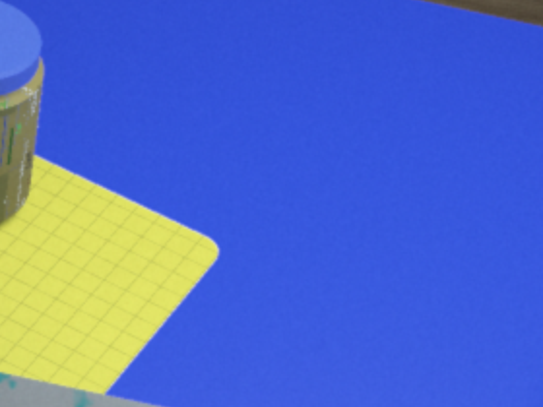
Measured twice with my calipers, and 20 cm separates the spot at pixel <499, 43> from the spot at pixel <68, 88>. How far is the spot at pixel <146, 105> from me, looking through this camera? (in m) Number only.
1.25
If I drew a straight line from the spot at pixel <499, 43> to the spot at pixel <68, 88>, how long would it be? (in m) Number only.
0.2
